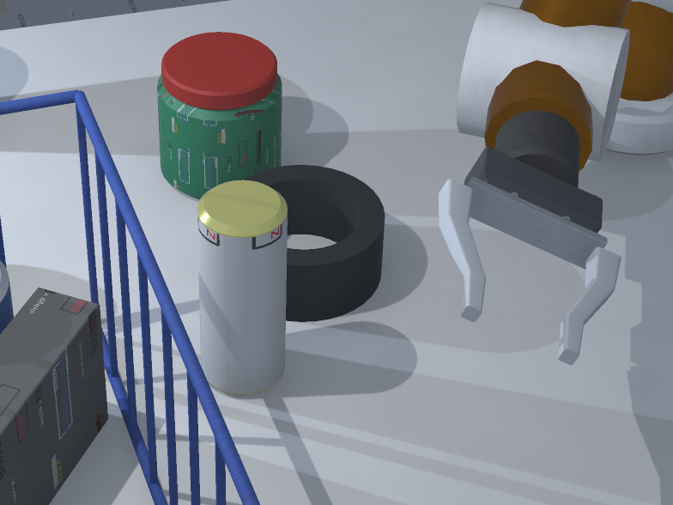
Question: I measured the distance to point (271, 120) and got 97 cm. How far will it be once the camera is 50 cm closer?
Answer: Going by the figure you gave, it's 47 cm.

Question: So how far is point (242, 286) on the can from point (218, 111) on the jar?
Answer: 16.4 cm

